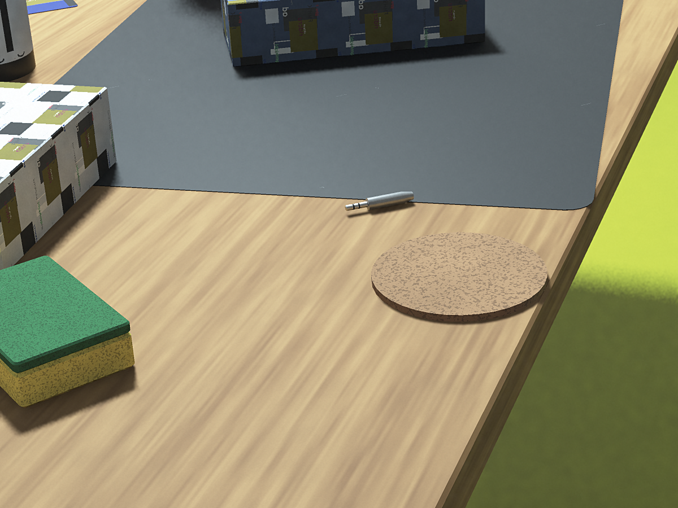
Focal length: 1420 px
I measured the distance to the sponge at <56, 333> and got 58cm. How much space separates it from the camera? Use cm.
58
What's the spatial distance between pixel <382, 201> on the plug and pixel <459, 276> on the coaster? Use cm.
8.7
